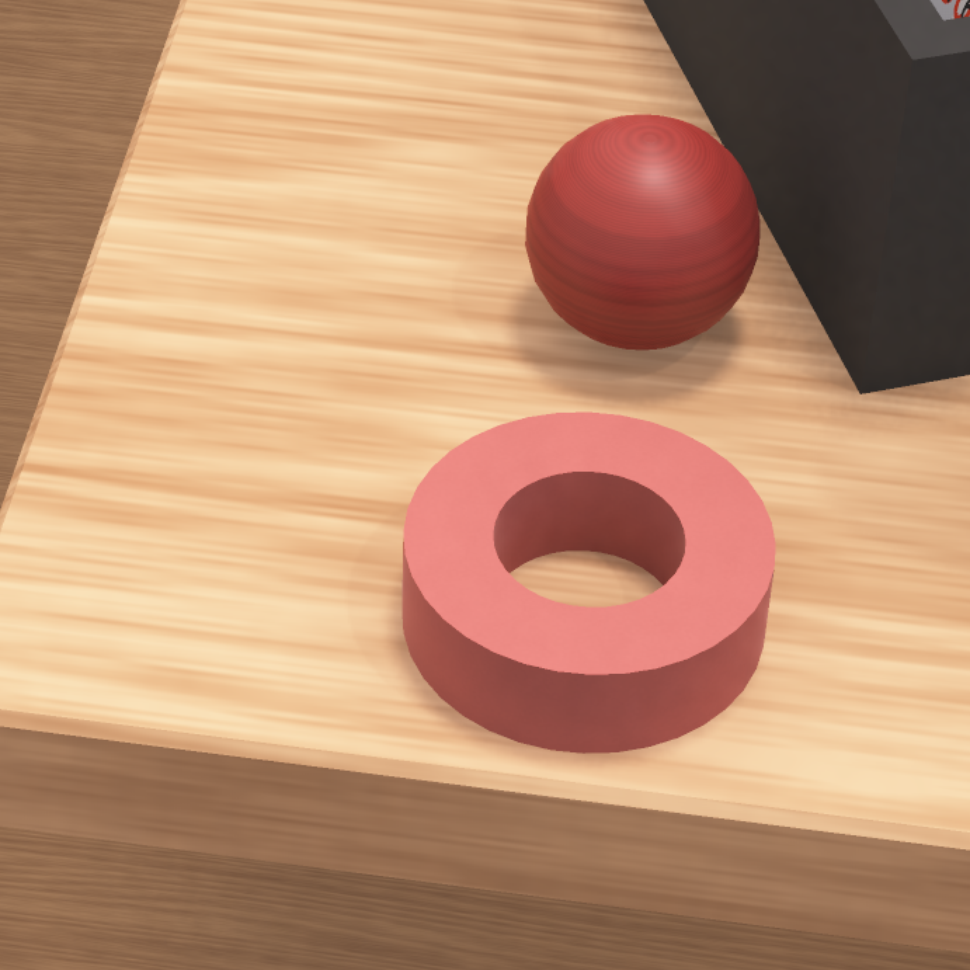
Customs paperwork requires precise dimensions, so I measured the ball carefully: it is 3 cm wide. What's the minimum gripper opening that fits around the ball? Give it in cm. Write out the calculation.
Real size ≈ 3.0 cm, as given
There's nothing to calculate: the width is 3.0 cm.
